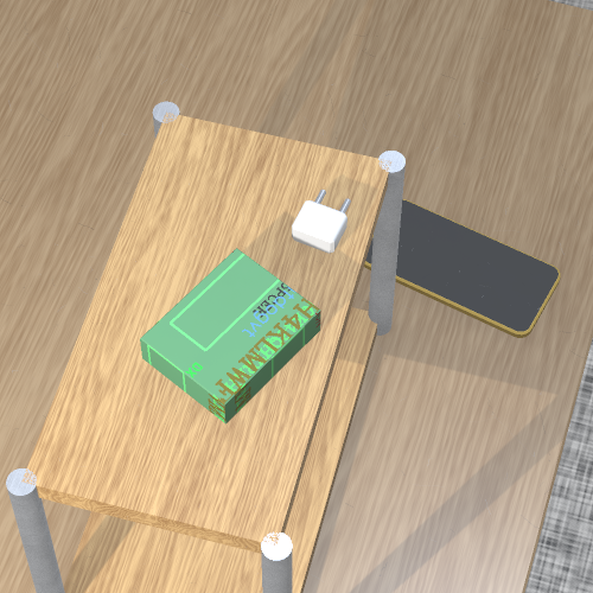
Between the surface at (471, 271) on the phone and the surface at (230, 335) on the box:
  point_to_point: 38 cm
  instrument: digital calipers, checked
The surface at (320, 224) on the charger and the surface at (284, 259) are 4 cm apart.
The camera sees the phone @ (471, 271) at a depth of 158 cm.
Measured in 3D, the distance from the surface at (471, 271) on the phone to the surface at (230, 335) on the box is 38 cm.
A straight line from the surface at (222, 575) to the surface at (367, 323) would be 25 cm long.
